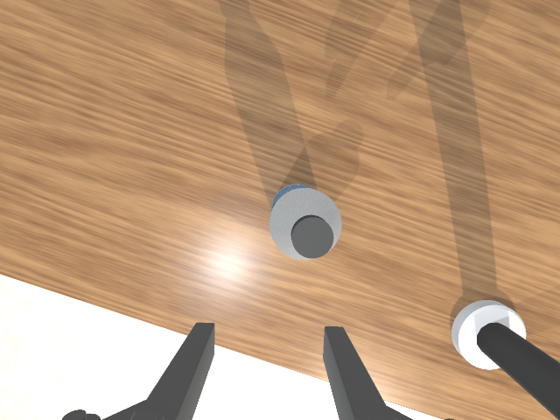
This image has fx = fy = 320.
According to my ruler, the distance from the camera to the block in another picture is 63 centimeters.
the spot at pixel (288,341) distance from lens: 44 centimeters
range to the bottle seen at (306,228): 23 centimeters
